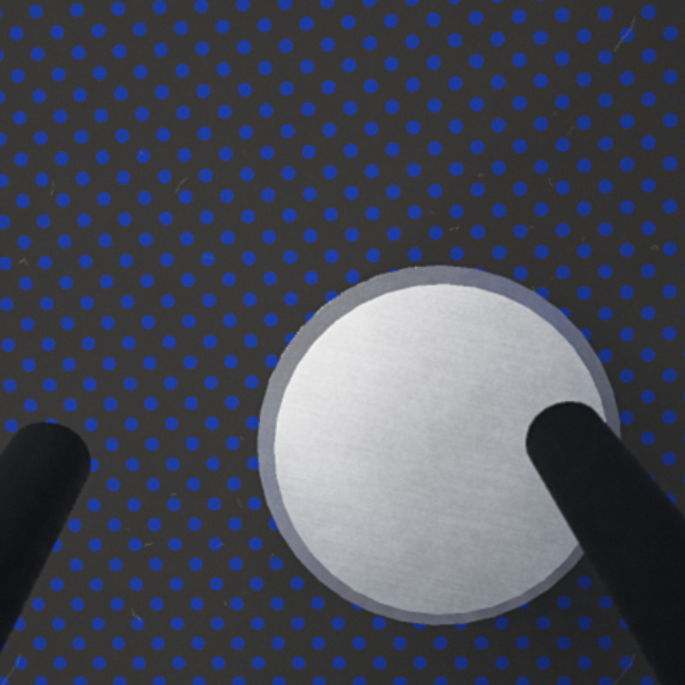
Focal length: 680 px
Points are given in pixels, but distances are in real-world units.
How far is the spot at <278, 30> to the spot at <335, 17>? 2cm.
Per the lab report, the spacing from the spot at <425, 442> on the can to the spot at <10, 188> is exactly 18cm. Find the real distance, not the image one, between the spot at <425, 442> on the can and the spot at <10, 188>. 18cm.
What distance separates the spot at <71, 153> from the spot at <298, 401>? 15.2cm.
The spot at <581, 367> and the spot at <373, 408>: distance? 3.9cm.
